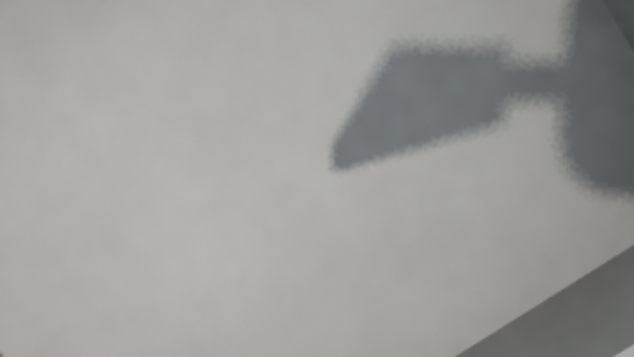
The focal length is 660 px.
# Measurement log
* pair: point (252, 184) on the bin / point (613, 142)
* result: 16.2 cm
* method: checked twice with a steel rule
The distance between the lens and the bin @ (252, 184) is 30.3 cm.
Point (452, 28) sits 28.5 cm from the camera.
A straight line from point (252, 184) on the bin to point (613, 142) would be 16.2 cm long.
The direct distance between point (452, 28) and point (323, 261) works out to 11.9 cm.
